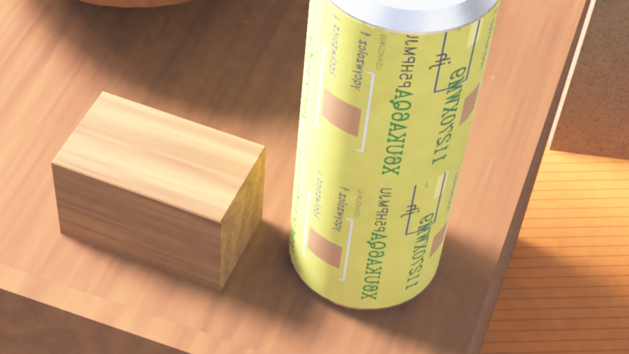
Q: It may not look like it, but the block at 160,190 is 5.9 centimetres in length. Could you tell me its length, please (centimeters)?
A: 5.9 centimetres
